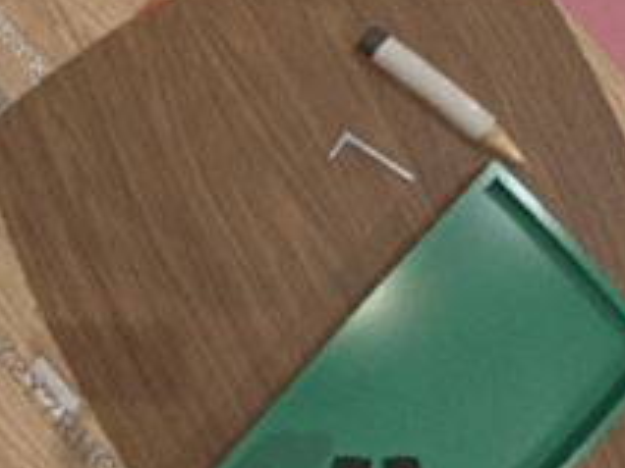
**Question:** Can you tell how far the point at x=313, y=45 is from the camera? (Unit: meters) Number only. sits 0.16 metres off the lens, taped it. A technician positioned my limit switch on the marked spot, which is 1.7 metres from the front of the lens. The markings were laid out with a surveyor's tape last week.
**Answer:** 0.16

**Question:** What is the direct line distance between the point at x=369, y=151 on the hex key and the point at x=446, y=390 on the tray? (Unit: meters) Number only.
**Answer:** 0.08

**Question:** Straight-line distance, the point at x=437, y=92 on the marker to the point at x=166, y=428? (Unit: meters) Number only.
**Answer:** 0.142

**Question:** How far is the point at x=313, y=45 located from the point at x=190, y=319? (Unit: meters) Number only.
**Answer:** 0.099

